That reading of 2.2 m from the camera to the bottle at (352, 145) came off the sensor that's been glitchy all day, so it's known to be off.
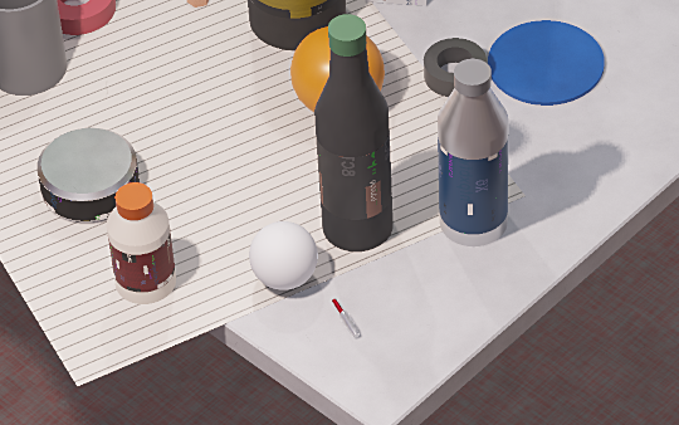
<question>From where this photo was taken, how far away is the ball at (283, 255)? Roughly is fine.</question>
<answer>I'd say 2.3 m.</answer>
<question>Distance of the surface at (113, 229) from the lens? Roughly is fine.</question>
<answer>2.3 m from the camera.</answer>
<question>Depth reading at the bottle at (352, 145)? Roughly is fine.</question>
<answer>I'd estimate 2.3 m.</answer>
